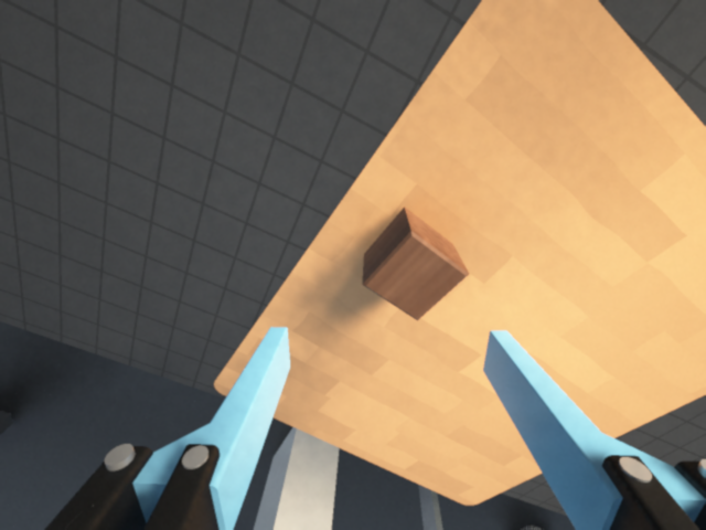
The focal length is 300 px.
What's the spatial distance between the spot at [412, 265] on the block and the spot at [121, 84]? ~14 cm.
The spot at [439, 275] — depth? ~12 cm.
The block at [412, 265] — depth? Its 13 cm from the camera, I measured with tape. 13 cm.
